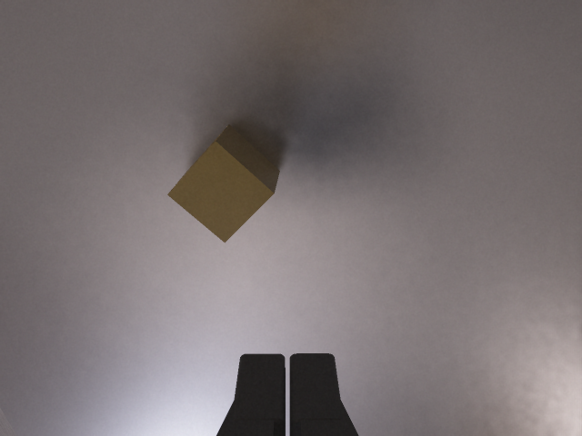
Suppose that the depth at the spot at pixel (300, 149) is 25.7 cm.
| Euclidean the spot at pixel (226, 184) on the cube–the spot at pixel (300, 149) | 4.8 cm. |
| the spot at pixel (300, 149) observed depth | 25.7 cm. |
